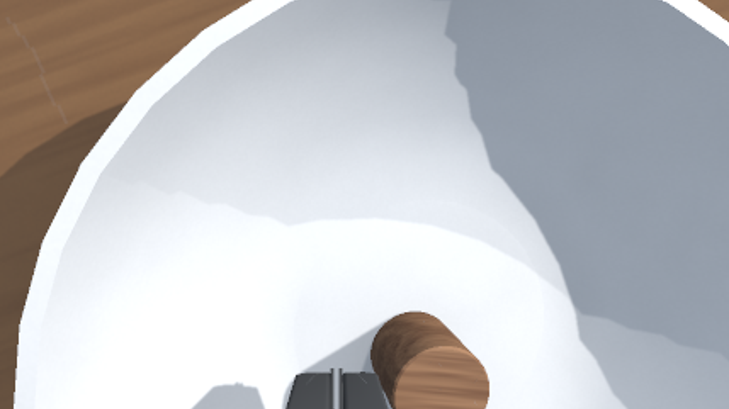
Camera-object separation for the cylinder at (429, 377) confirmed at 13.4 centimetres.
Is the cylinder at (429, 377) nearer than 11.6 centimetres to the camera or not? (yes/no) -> no
